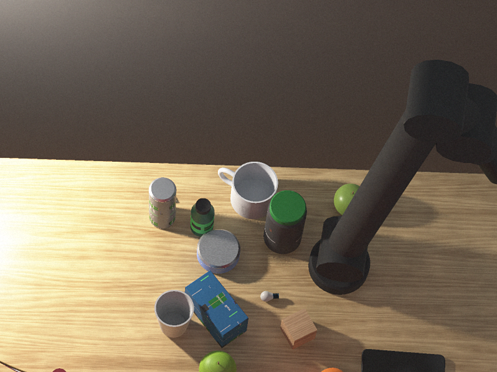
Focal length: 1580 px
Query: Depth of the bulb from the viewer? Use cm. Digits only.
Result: 308
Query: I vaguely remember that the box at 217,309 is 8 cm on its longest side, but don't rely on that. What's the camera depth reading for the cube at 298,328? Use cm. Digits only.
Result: 302
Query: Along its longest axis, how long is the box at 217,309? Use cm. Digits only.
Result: 13
